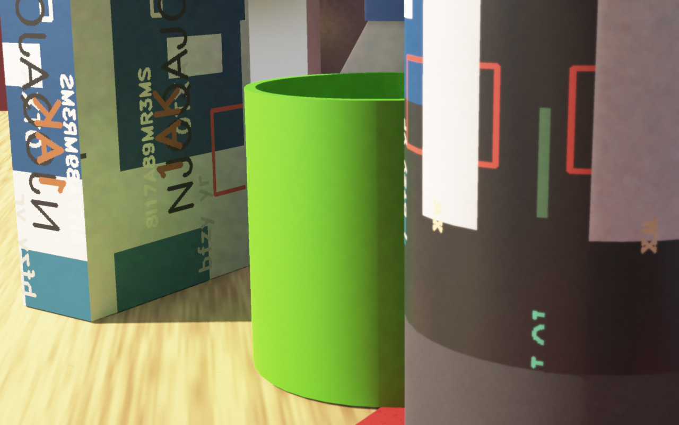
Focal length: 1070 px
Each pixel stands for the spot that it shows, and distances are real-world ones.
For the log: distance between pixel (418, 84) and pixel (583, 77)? 3.7 centimeters
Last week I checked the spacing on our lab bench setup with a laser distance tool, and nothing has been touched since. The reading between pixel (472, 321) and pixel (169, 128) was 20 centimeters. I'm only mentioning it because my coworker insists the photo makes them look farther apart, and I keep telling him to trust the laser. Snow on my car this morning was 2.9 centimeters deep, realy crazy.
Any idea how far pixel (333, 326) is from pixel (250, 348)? 5.8 centimeters
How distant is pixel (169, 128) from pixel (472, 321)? 20 centimeters
